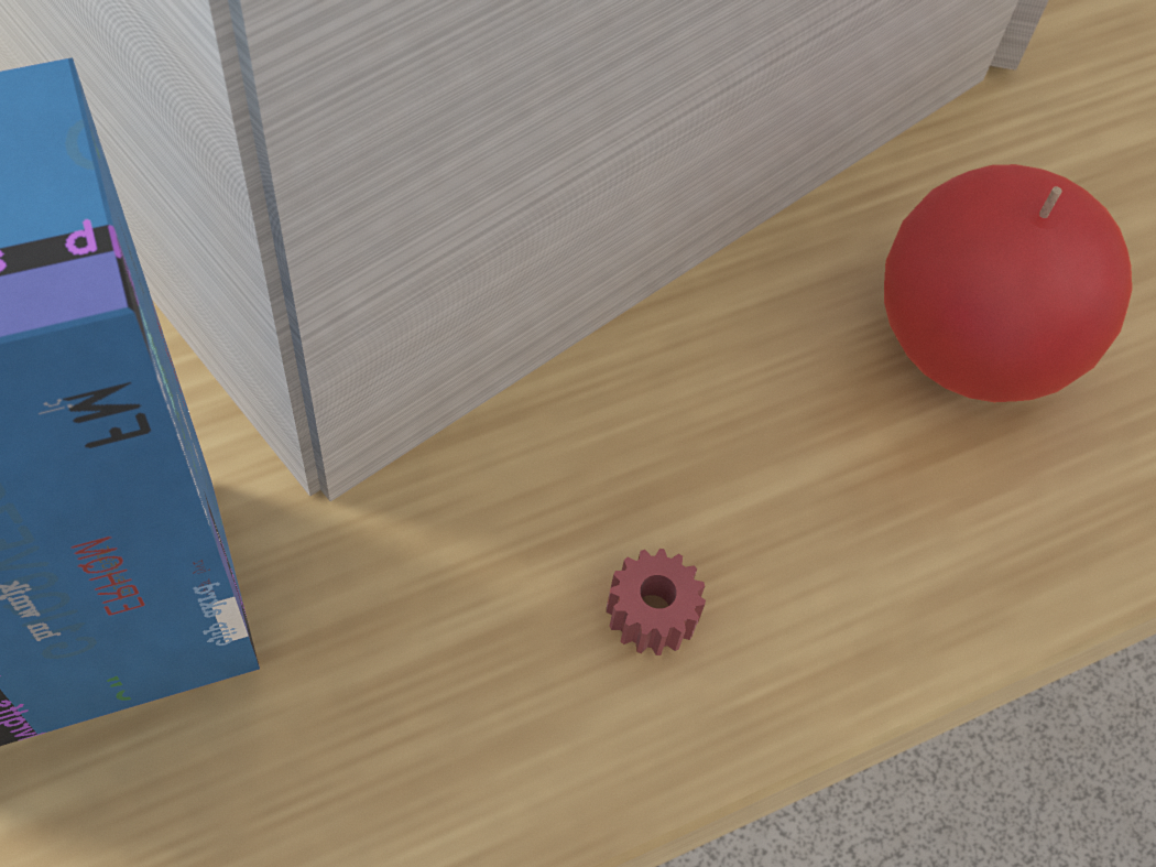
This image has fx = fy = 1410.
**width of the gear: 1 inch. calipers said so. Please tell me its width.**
1 inch

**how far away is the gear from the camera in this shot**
About 15.4 inches

